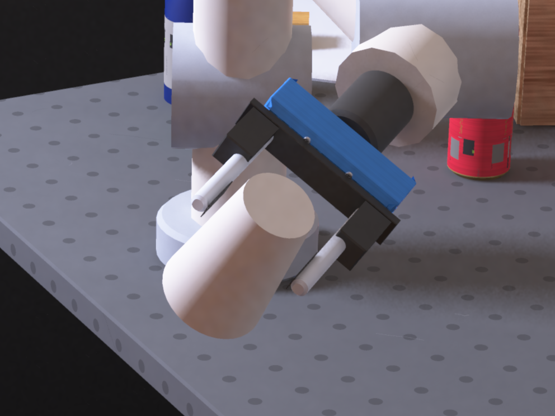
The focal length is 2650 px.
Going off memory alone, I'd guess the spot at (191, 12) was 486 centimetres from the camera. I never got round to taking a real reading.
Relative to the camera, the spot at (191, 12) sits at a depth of 232 centimetres.
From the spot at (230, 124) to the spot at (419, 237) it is 22 centimetres.
